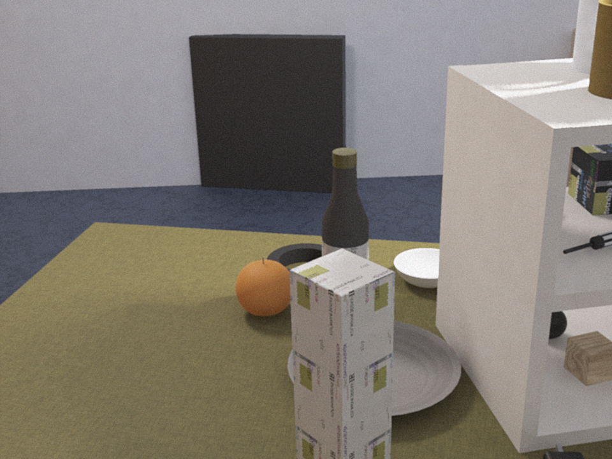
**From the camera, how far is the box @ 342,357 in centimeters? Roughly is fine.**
about 68 cm

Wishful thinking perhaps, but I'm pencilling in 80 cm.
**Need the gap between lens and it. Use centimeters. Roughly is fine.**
about 68 cm

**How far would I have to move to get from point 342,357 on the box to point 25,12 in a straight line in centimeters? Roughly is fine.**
about 367 cm

